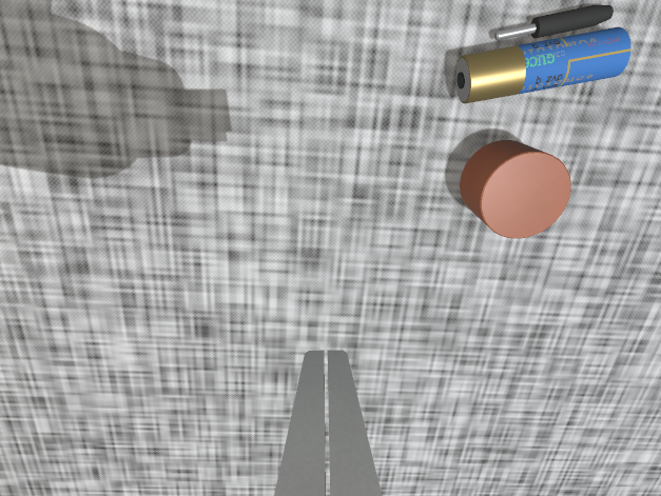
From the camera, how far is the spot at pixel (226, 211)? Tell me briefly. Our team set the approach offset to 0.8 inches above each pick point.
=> The spot at pixel (226, 211) sits about 8.8 inches away.
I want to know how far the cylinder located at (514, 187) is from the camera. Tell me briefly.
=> 7.6 inches, roughly.
